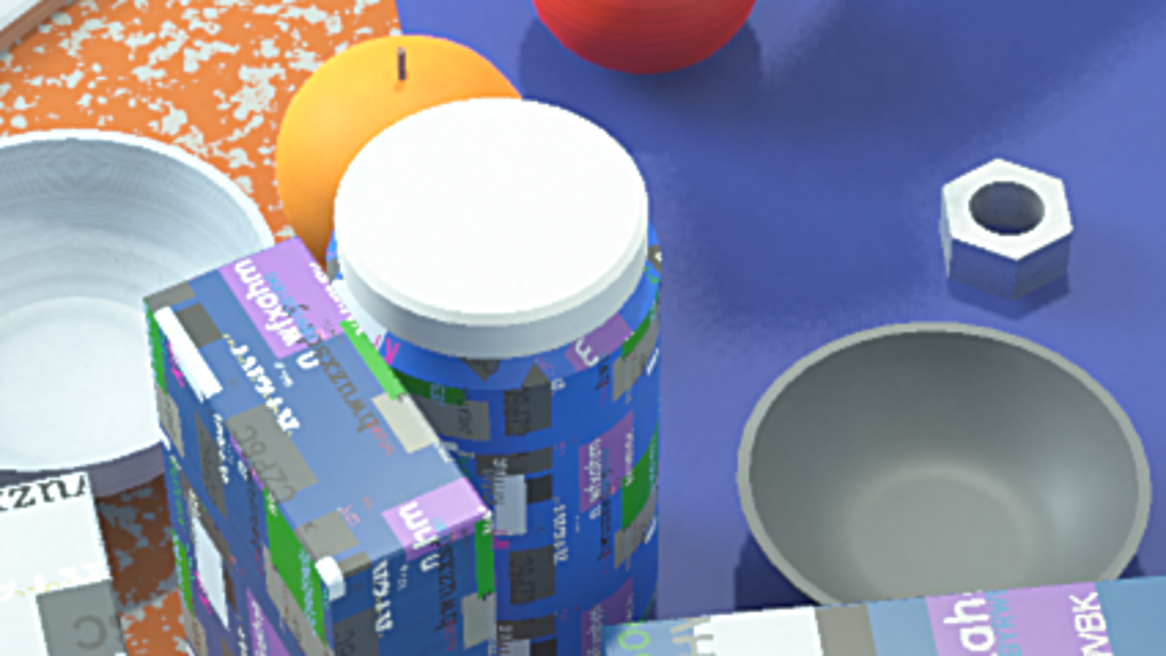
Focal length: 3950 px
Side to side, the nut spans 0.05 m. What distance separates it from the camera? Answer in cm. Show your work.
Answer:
True span = 5.0 cm (as stated)
Edges: (942, 230), (1071, 230)
Apparent span = 1071 - 942 = 129 px
Depth = focal length * true span / apparent span = 3950 * 5.0 / 129 = 153.1 cm
